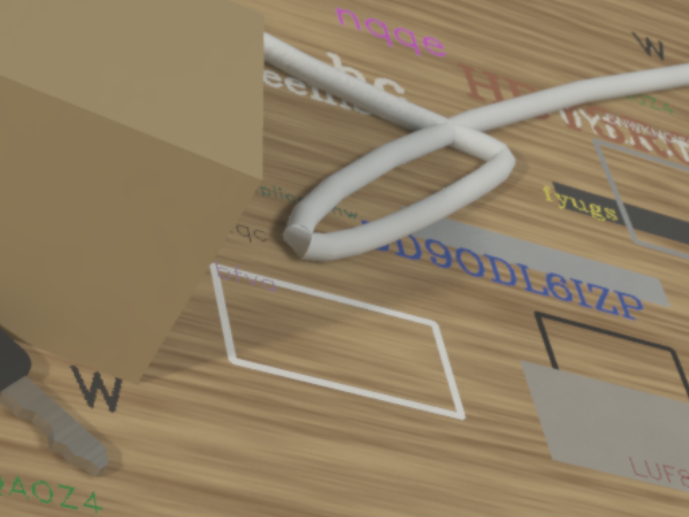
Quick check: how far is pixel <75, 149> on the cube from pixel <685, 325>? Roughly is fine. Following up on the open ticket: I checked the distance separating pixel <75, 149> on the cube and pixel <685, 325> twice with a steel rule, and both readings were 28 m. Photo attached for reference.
I think there's been a mix-up: it looks like 0.21 m, not 28 m.
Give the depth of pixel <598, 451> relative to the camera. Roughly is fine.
0.5 m
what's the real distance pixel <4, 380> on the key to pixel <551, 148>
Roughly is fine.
0.22 m
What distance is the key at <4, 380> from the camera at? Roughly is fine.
0.42 m
